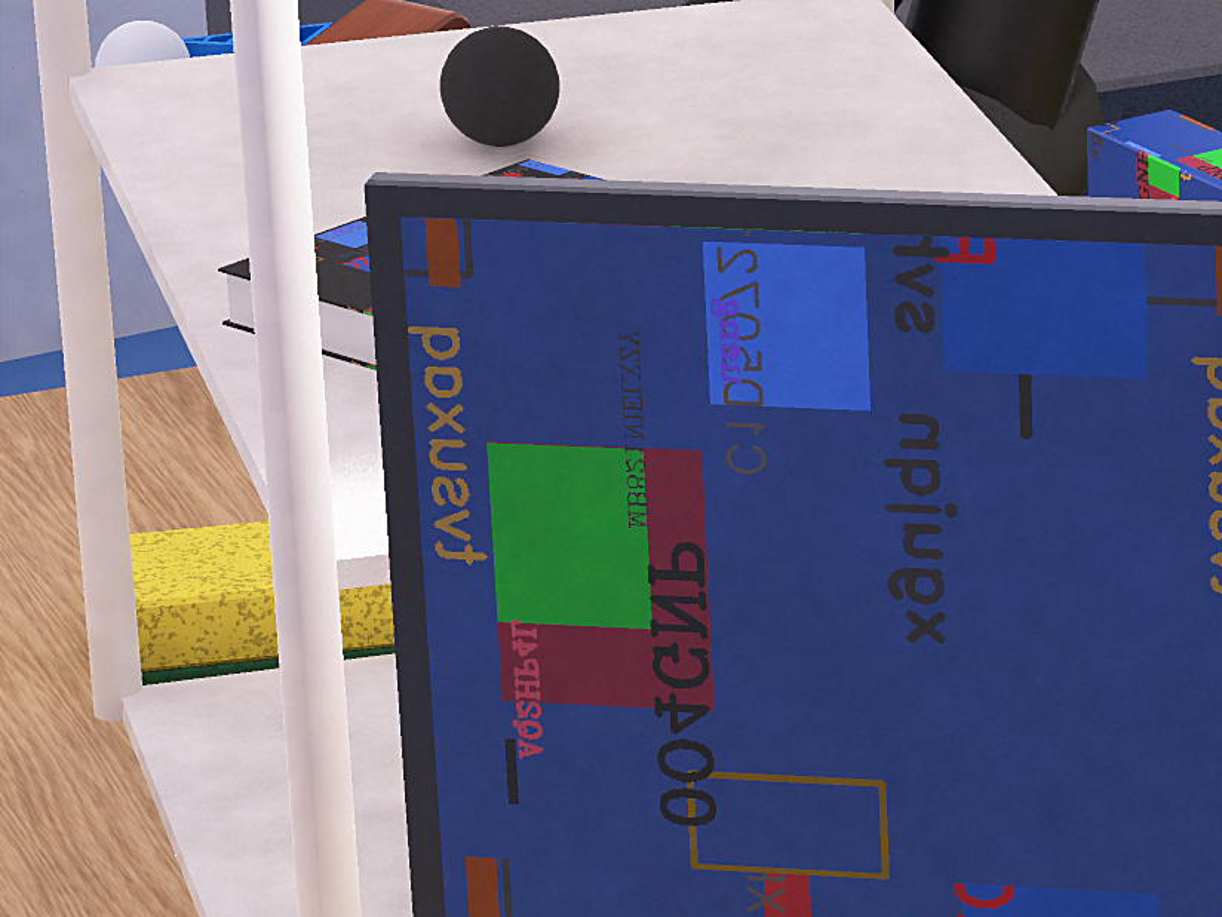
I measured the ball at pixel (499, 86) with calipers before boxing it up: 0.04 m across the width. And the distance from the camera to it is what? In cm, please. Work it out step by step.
True size ≈ 4.0 cm (given)
Opposite edges: (457, 44), (541, 128)
Size in pixels = √((541 − 457)² + (128 − 44)²) = 119 px
Focal length ≈ 6600 px
Depth = focal length × true size ÷ size in pixels = 6600 × 4.0 ÷ 119 = 221.8 cm
